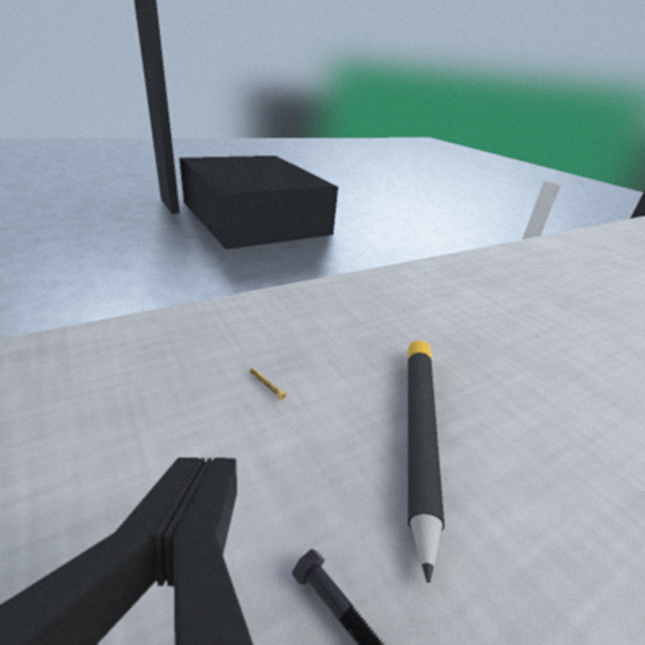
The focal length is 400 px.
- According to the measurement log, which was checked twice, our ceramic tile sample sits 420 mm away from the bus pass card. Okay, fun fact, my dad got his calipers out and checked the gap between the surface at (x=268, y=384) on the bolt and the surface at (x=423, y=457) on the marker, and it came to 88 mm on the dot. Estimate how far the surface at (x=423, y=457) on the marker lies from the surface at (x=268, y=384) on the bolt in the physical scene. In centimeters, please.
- 8.8cm
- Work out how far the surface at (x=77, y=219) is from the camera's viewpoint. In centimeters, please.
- 220.3cm
